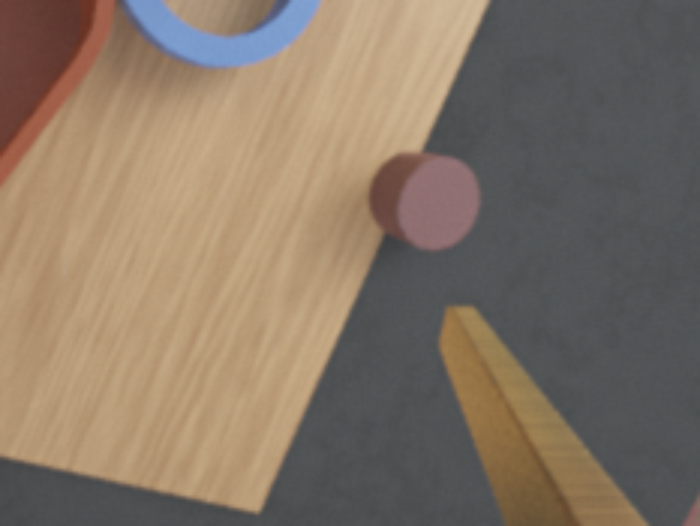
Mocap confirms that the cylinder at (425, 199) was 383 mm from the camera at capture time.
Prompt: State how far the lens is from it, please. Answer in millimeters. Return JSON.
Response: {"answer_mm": 383}

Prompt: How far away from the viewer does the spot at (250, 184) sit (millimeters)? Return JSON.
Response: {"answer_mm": 369}

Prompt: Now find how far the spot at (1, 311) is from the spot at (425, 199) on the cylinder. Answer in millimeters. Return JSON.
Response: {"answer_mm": 247}

